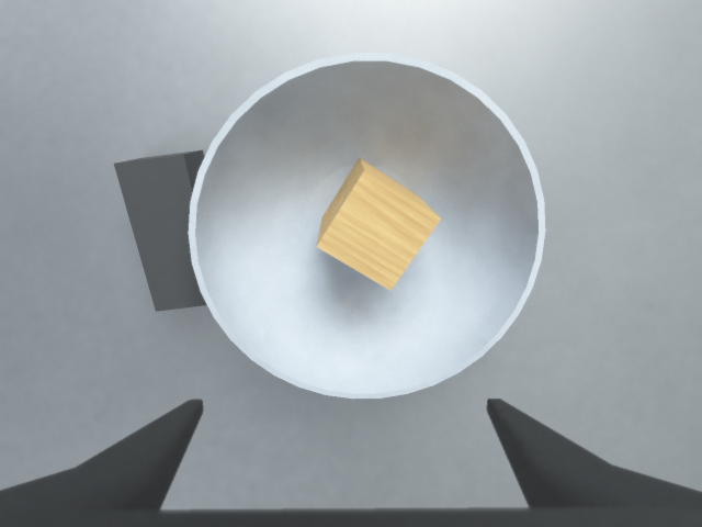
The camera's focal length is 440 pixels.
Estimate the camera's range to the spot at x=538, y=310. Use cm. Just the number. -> 27
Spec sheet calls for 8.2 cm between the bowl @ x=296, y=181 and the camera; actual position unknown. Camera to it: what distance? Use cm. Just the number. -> 23.7
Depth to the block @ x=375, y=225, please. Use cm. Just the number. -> 18.7
